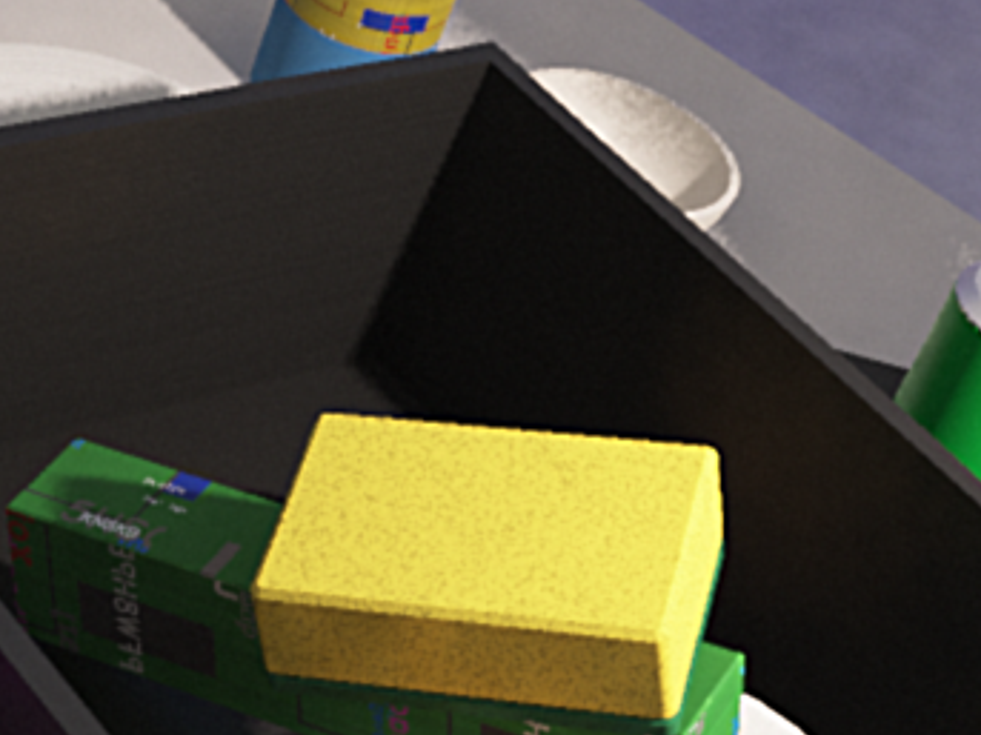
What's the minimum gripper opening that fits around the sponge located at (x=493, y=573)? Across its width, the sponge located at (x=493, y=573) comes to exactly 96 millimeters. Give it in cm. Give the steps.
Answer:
Physical size ≈ 9.6 cm, as given
Answer: 9.6 cm
